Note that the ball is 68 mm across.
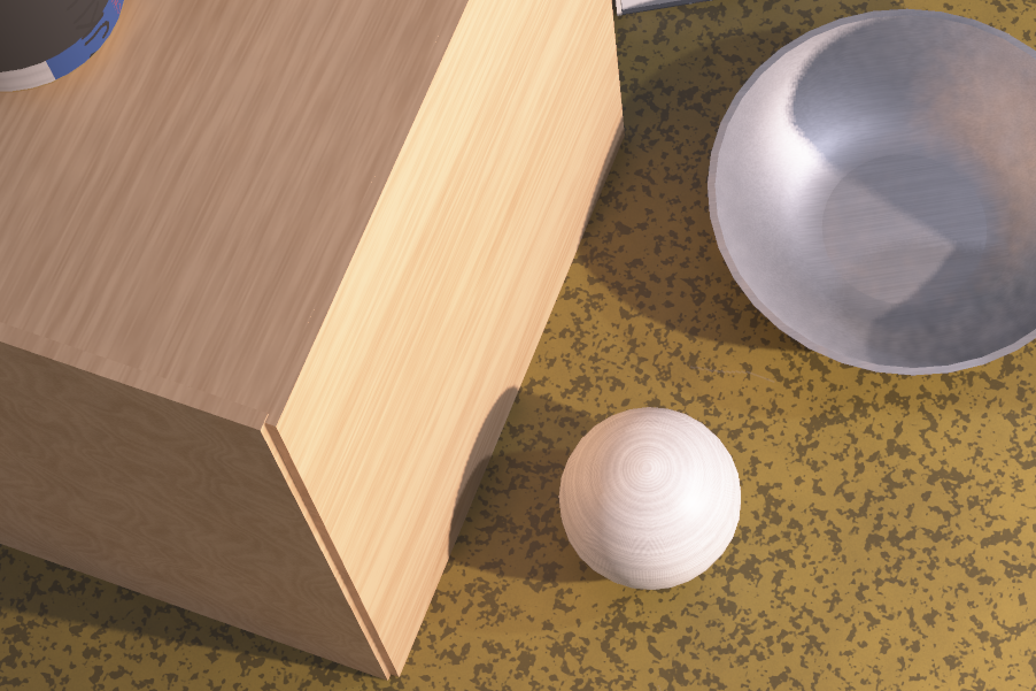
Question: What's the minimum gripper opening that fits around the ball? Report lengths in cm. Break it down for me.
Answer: Actual size = 6.8 cm, as given
Answer: 6.8 cm
